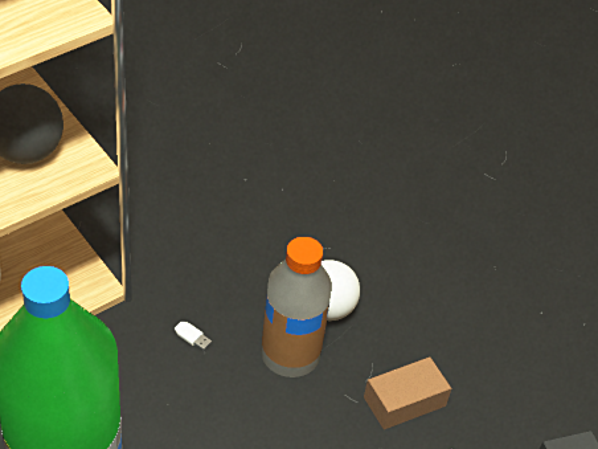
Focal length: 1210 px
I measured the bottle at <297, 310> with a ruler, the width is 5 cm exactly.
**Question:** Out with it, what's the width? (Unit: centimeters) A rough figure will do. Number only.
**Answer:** 5

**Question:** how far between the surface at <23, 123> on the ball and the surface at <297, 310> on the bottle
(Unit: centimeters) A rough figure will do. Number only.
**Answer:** 27

